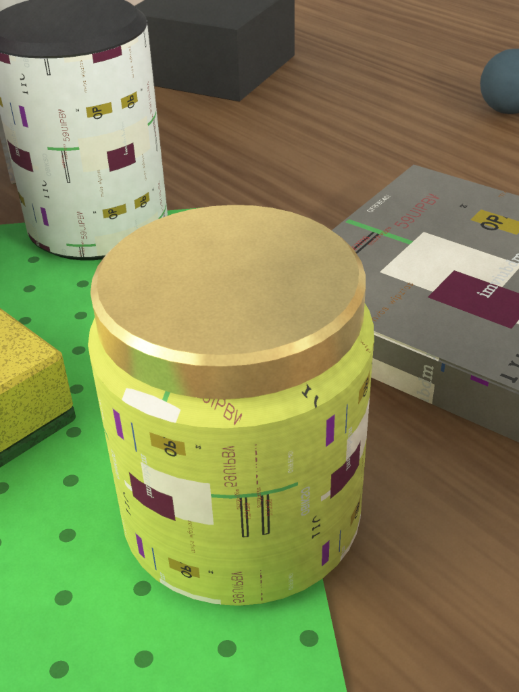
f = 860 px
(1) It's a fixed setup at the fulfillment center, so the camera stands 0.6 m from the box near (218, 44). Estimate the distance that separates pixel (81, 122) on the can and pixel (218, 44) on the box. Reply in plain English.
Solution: Straight line: 0.224 m.
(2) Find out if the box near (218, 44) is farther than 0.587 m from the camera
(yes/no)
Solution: yes
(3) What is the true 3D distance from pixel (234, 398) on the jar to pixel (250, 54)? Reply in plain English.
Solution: It comes to 0.441 m.
